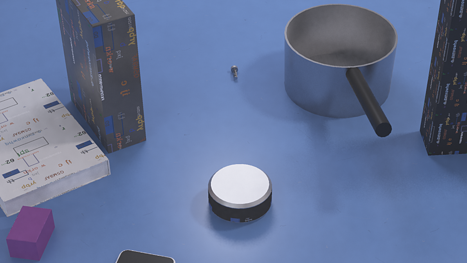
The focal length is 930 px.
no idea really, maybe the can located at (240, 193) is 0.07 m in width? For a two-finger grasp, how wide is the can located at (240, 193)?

roughly 0.08 m

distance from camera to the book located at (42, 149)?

Roughly 1.29 m from the viewpoint.

